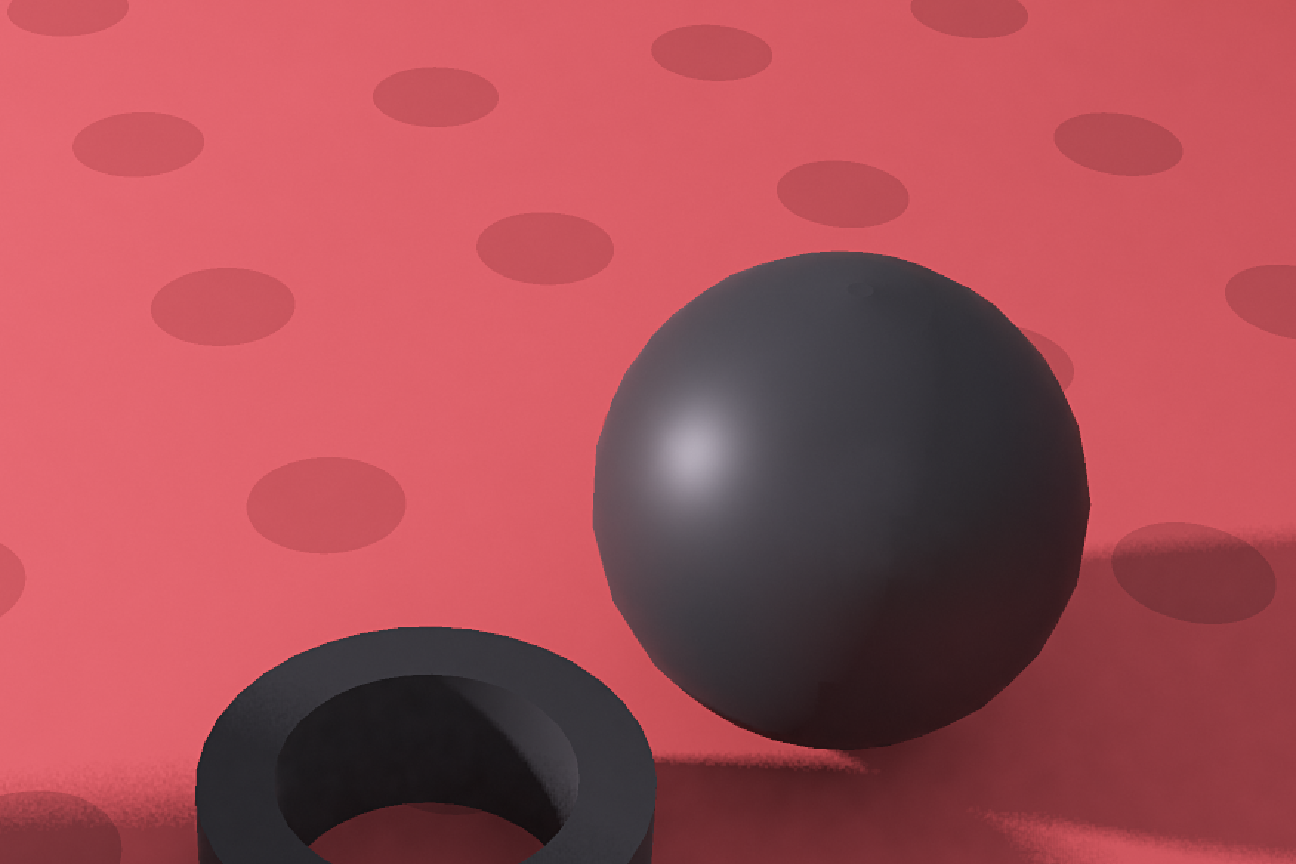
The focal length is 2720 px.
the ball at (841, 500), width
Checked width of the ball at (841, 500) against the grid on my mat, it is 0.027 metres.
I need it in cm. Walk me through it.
Actual size ≈ 2.7 cm (from the question)
So the width is 2.7 cm.
